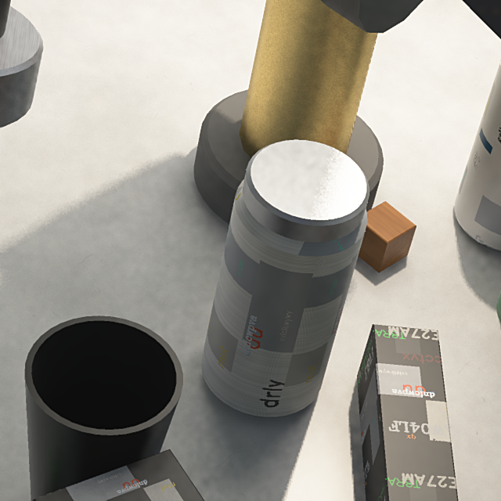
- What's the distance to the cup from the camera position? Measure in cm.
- Maybe 83.2 cm.
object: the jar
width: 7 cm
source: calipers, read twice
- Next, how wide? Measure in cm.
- That's given as 7 cm.
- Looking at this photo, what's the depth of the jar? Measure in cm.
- It's 91.4 cm away.
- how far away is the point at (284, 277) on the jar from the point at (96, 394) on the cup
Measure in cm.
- 11.5 cm
